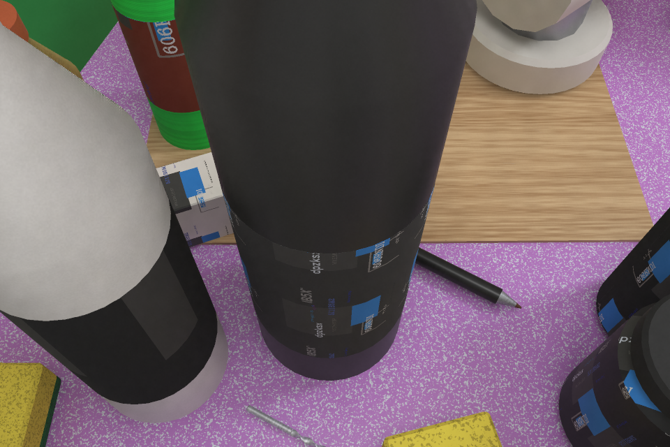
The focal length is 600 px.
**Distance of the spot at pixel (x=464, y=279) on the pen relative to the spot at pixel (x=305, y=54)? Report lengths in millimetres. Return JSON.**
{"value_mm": 254}

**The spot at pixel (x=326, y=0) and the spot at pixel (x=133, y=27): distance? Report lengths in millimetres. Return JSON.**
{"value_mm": 243}

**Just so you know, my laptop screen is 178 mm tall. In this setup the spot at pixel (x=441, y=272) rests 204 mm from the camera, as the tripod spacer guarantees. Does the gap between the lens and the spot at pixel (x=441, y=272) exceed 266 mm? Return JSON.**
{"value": false}

